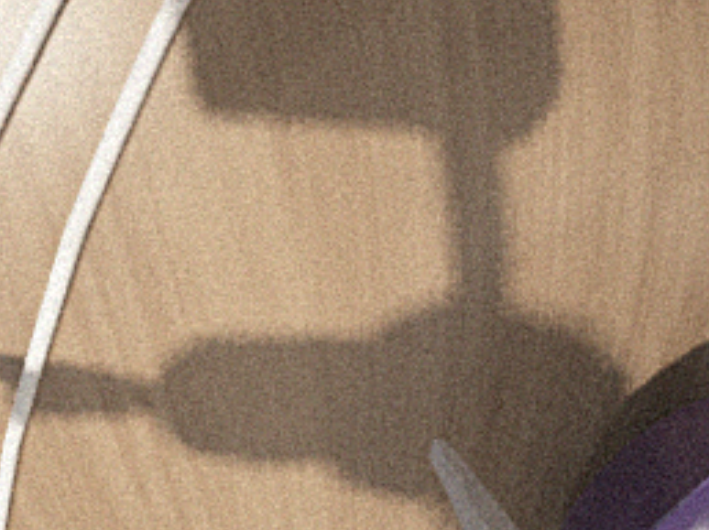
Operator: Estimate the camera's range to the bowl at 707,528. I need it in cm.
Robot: 21.2 cm
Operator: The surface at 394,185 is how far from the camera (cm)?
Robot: 12.4 cm
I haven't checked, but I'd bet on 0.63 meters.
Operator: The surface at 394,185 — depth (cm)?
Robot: 12.4 cm
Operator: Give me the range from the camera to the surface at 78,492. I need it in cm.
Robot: 13.4 cm
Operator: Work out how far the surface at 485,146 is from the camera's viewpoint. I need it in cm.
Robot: 12.6 cm
